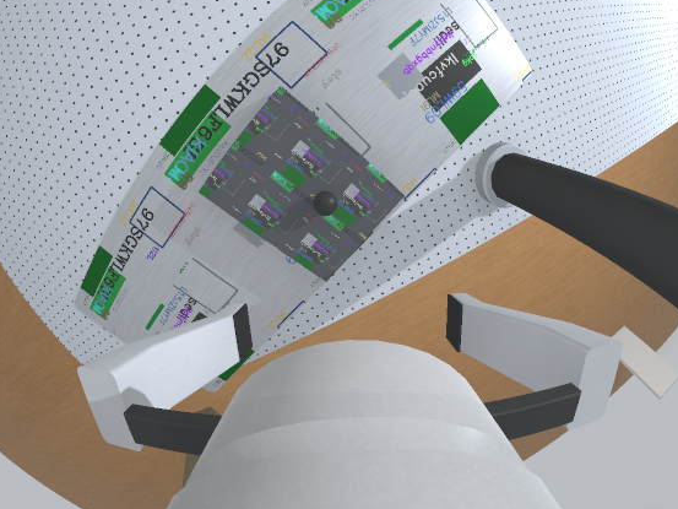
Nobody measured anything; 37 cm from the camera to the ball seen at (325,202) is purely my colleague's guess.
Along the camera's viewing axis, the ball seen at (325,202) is 31 cm out.
